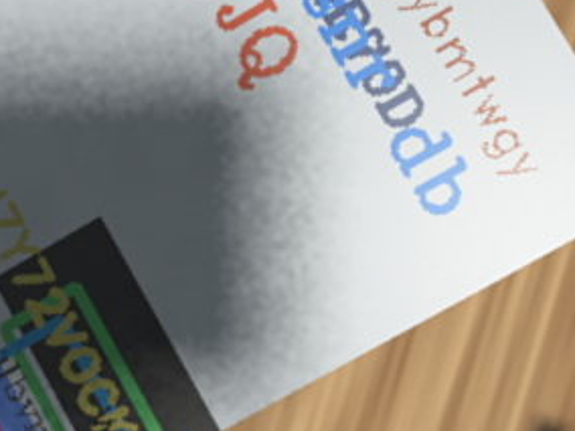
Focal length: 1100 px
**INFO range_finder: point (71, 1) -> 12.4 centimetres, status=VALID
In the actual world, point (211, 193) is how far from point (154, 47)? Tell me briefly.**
1.8 centimetres

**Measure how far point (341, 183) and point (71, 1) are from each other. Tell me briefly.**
It comes to 3.7 centimetres.

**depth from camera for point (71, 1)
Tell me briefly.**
That's 12.4 centimetres.

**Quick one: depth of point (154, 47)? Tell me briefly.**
It's 12.4 centimetres away.

